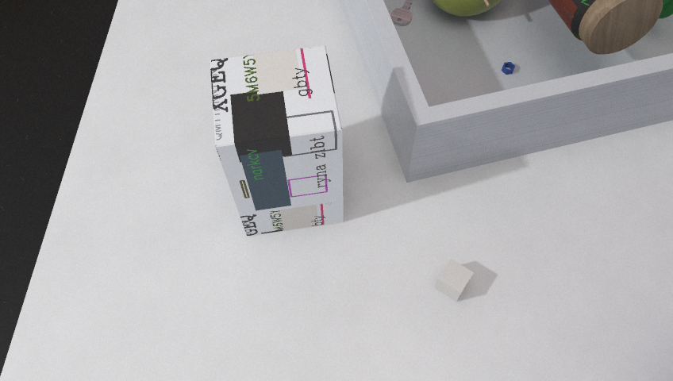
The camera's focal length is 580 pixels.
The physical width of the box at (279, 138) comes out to 72 mm.
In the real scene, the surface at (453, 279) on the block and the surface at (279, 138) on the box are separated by 156 mm, point to point.
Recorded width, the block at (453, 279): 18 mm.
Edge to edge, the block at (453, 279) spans 18 mm.
